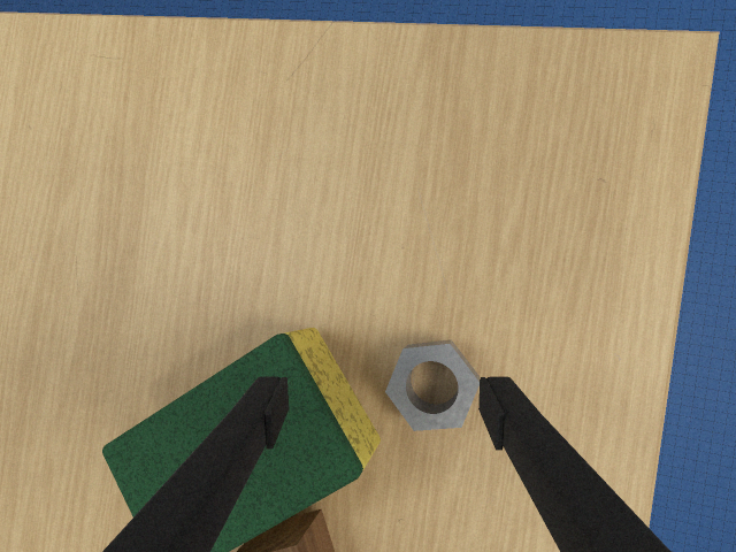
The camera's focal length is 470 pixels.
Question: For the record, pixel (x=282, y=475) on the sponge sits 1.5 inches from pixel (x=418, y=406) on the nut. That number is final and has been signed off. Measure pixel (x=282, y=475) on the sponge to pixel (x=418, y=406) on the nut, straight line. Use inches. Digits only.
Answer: 1.5

